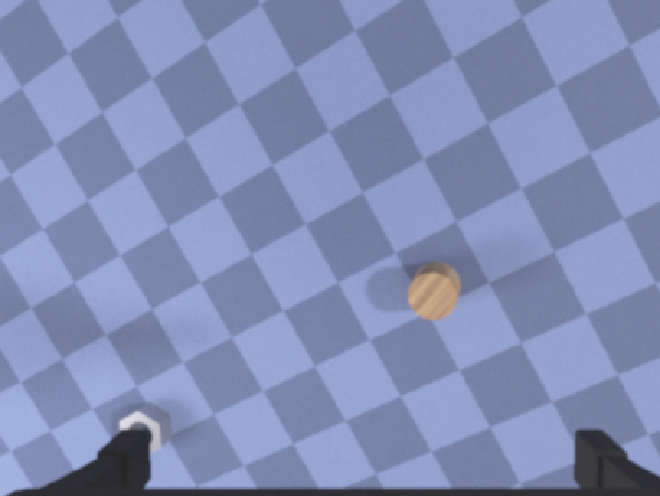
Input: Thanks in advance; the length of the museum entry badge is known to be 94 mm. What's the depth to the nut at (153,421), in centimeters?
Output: 37.3
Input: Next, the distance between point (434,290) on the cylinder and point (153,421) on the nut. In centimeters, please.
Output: 18.6
